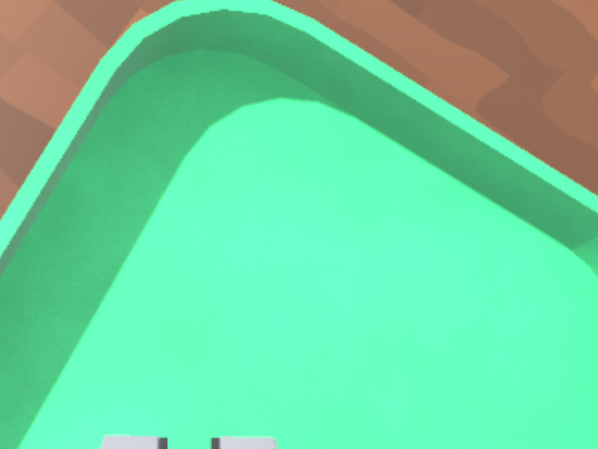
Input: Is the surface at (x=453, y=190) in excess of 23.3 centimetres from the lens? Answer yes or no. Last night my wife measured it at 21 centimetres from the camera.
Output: no
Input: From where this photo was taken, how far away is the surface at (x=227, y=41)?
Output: approx. 19.2 centimetres
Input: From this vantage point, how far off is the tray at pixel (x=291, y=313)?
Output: approx. 18.9 centimetres
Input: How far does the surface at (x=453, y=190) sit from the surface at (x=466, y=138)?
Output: approx. 2.1 centimetres
